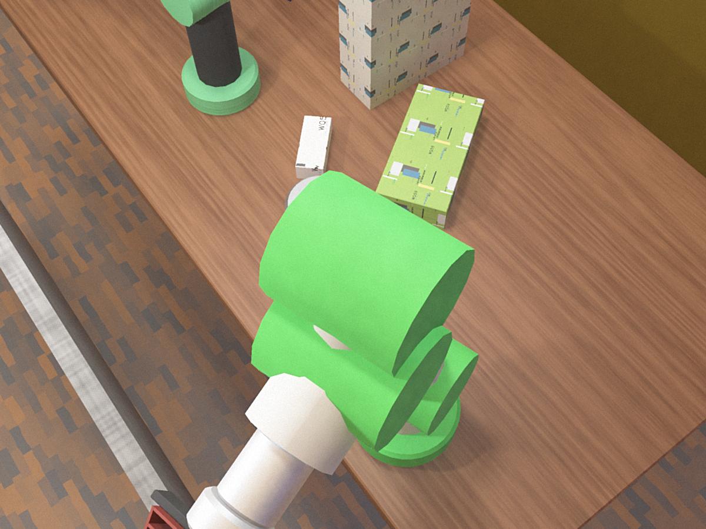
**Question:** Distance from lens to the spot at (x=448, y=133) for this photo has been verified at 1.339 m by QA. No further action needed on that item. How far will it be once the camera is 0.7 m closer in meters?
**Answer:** That comes to 0.639 m.

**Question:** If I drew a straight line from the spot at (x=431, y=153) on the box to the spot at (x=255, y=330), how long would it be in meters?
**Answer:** Straight line: 0.406 m.

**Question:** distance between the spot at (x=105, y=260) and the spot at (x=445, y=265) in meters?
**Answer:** 1.889 m

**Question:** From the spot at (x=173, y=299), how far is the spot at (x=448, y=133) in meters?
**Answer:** It comes to 1.152 m.

